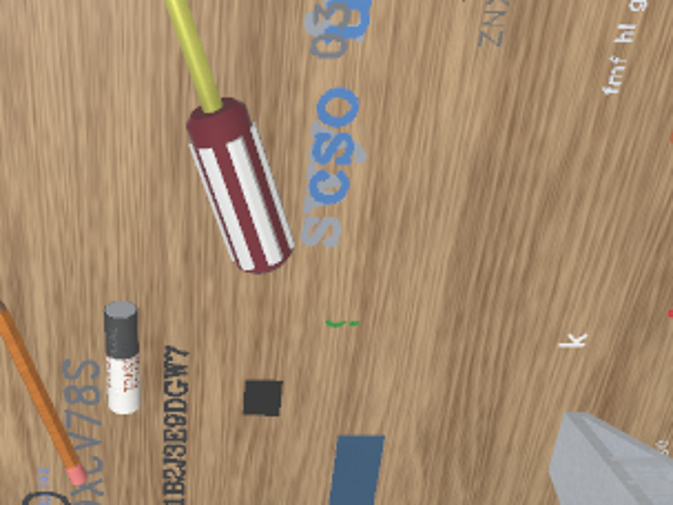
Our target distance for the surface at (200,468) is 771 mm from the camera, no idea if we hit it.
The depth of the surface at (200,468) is 404 mm.
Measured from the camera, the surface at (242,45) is 309 mm away.
